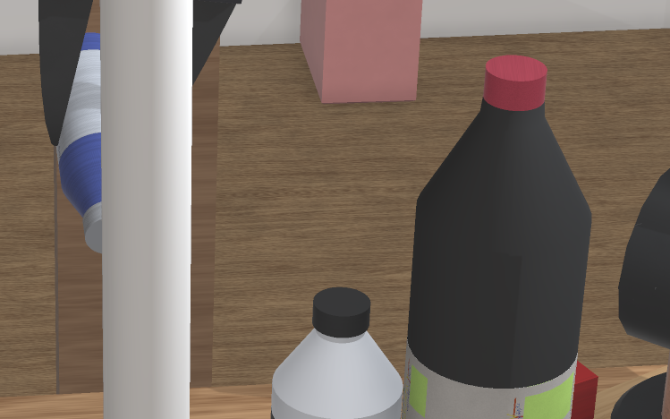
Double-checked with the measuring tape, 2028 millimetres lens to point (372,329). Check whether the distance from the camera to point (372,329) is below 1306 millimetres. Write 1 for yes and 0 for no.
0
